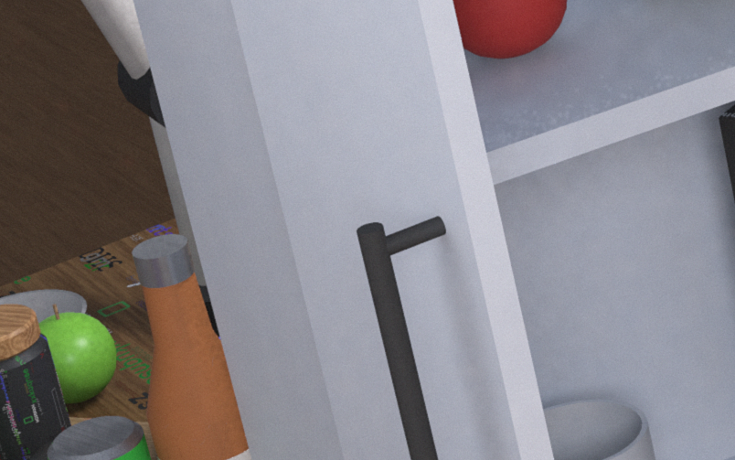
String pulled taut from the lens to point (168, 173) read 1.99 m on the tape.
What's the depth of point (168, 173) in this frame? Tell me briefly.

The answer is 1.99 m.

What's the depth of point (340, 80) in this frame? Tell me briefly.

It's 1.27 m away.

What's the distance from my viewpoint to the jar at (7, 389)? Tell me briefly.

Depth: 1.84 m.

